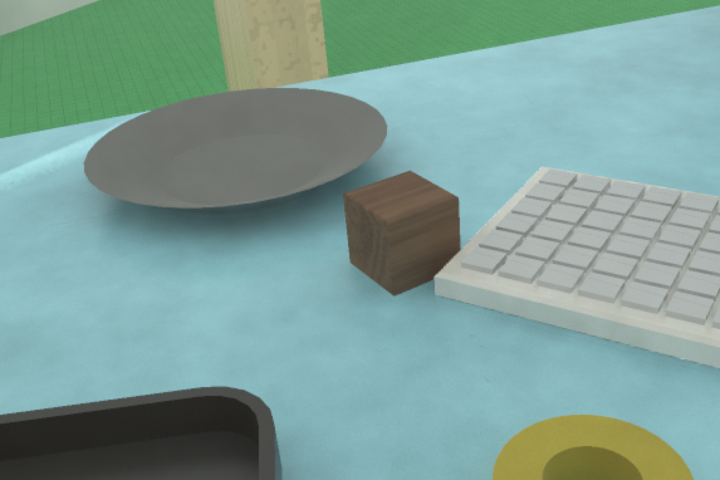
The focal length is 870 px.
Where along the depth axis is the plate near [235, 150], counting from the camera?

57.5 centimetres.

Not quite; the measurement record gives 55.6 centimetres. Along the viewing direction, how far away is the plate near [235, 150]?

55.6 centimetres.

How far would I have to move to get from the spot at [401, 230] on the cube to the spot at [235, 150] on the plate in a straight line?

20.5 centimetres.

